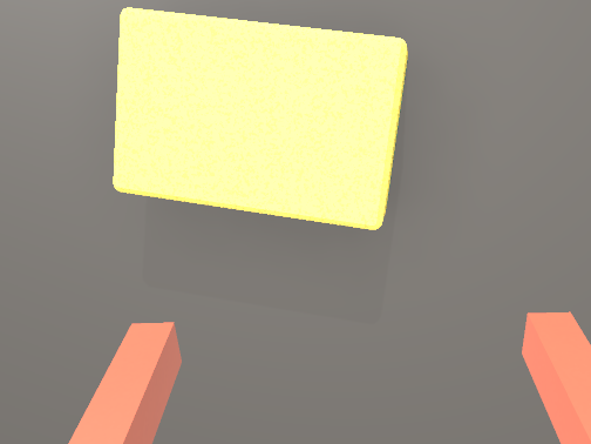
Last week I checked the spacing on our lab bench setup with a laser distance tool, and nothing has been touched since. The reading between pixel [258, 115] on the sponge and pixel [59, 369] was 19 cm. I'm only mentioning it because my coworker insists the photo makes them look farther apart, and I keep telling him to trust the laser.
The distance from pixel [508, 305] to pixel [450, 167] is 7.2 cm.
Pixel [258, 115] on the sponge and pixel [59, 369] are 19 cm apart.
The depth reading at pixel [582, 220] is 24.6 cm.
